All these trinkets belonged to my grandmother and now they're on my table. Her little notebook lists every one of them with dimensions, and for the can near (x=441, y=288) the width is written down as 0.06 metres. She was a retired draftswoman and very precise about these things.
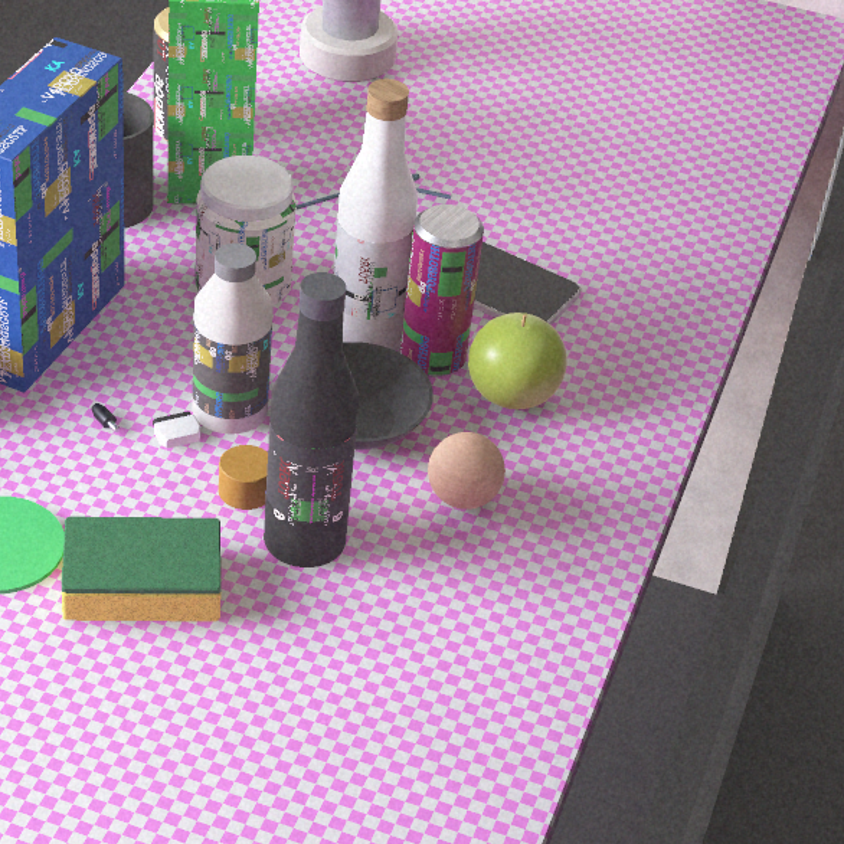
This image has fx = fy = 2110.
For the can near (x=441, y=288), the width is 0.06 metres.
